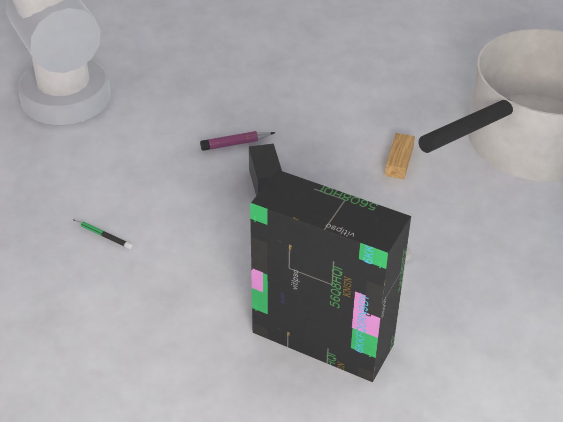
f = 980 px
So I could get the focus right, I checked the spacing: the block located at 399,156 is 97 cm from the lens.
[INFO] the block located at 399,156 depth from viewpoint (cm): 97
